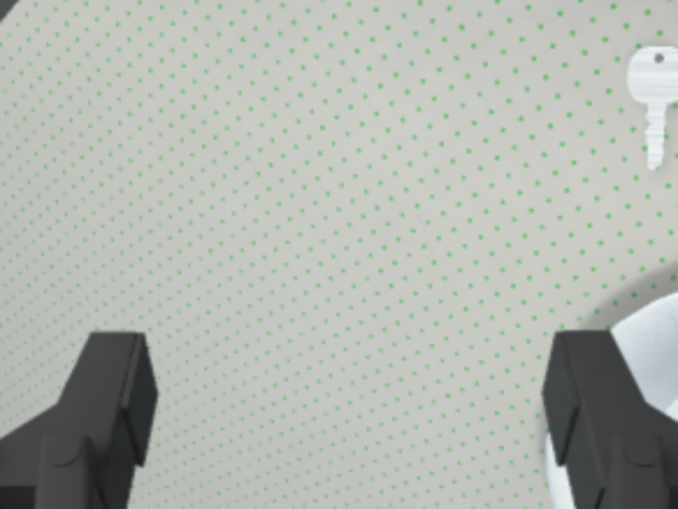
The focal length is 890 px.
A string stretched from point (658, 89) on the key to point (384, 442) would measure 251 mm.
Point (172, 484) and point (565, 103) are 378 mm apart.
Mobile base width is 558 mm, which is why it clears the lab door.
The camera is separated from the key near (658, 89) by 378 mm.
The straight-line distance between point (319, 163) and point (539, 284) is 127 mm.
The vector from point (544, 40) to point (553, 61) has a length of 10 mm.
